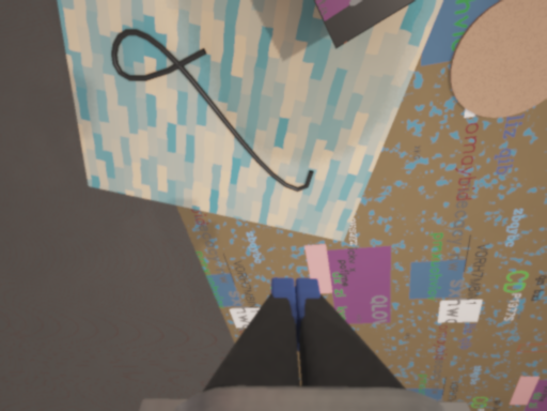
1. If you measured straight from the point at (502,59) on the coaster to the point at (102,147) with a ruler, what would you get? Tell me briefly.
~355mm
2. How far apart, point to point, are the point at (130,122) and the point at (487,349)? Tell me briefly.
~520mm
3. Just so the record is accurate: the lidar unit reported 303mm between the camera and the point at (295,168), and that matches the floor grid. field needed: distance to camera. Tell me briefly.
It's 303mm, as stated.
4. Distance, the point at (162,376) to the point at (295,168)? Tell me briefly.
I get 2586mm.
